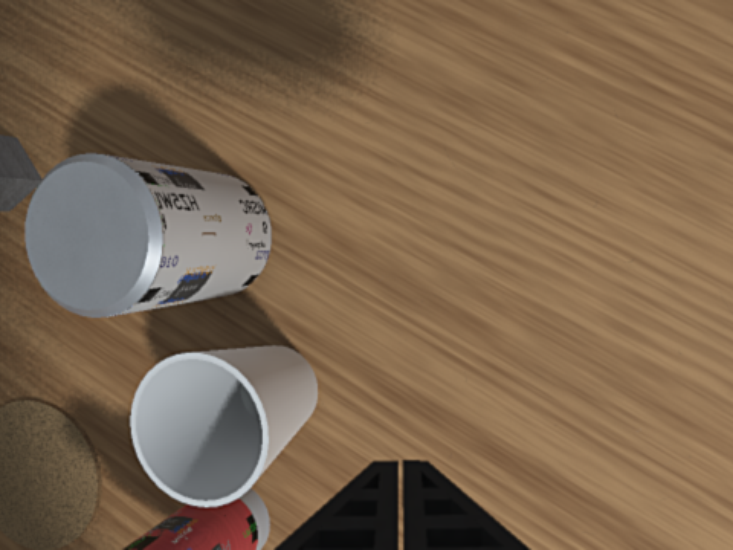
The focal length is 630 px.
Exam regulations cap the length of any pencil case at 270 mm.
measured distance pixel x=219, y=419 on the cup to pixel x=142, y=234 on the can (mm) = 135
